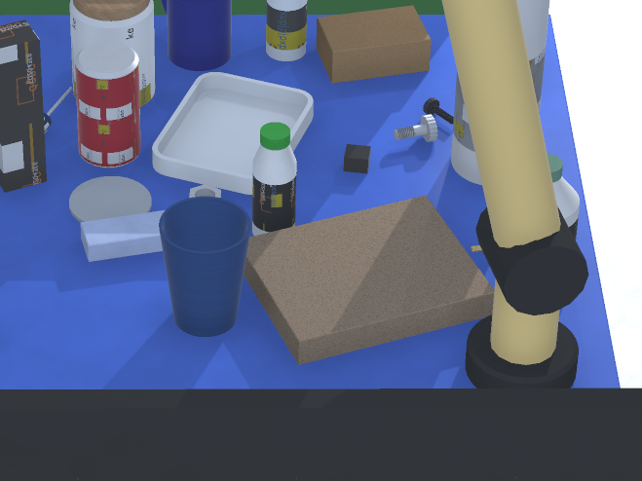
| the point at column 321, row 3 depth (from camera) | 323 cm. |
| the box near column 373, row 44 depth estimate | 286 cm. |
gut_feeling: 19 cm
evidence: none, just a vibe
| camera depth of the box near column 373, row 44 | 286 cm. |
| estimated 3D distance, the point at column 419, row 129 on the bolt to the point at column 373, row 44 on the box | 13 cm. |
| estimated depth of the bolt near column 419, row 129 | 278 cm. |
